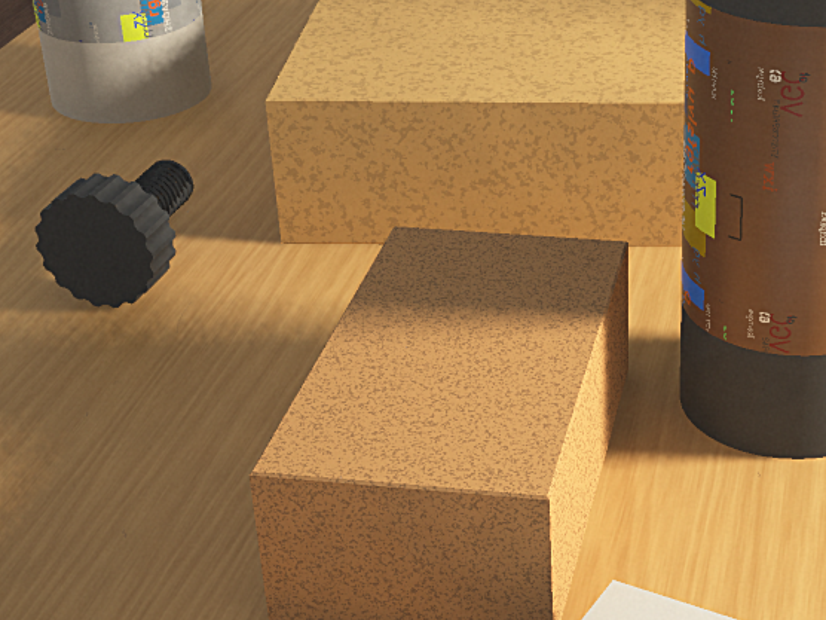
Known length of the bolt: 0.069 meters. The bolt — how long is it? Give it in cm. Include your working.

True span ≈ 6.9 cm (given)
So the length is 6.9 cm.
